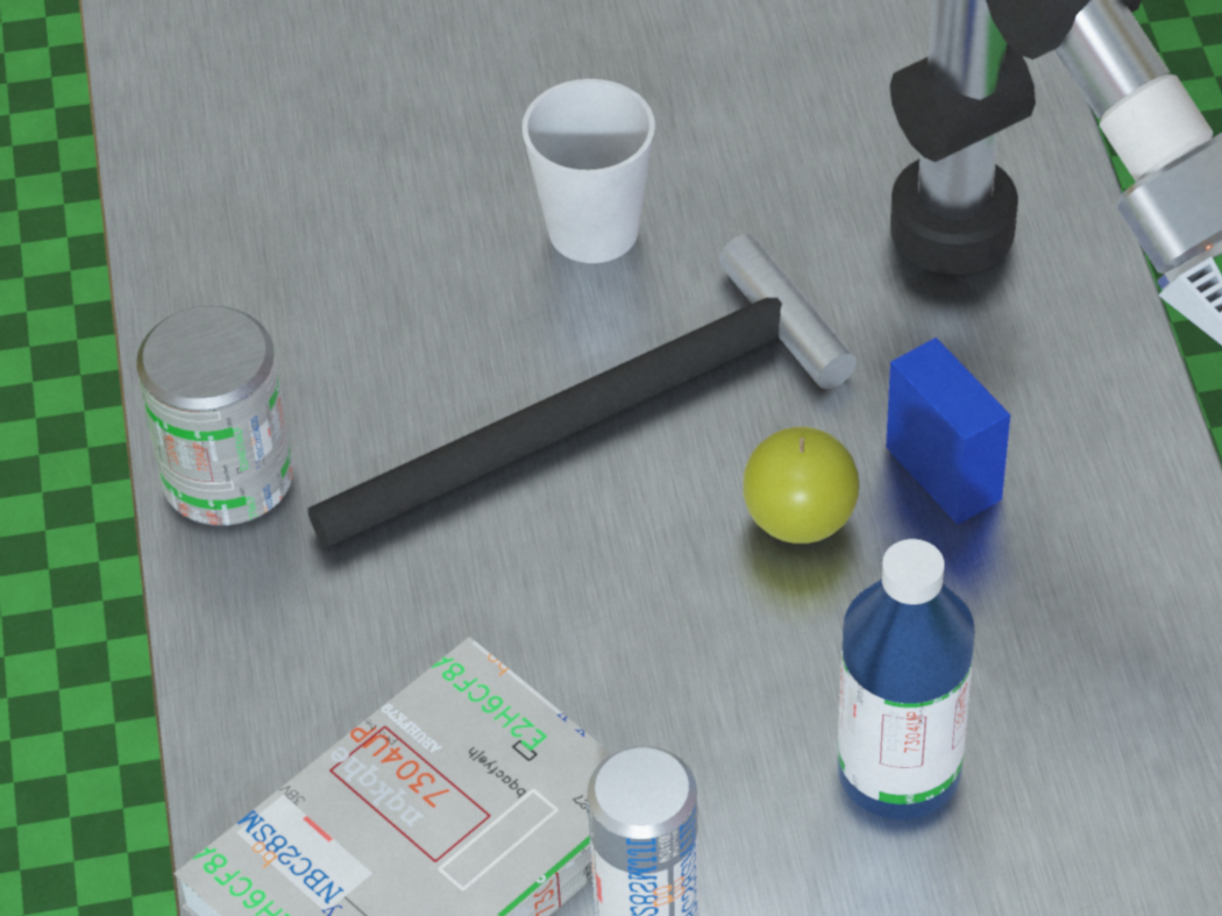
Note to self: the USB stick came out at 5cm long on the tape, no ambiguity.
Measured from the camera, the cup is 202cm away.
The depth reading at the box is 184cm.
